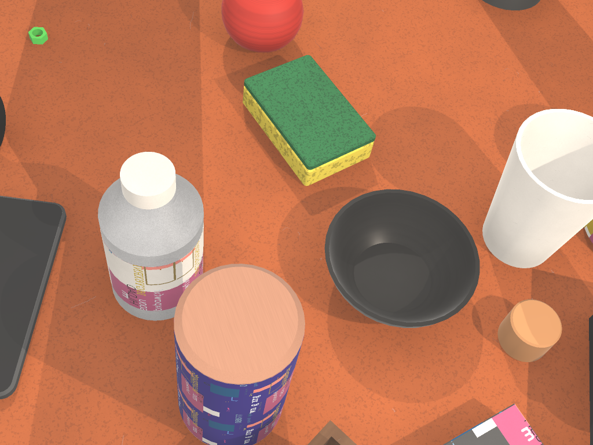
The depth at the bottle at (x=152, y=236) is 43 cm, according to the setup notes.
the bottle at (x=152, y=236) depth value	43 cm.
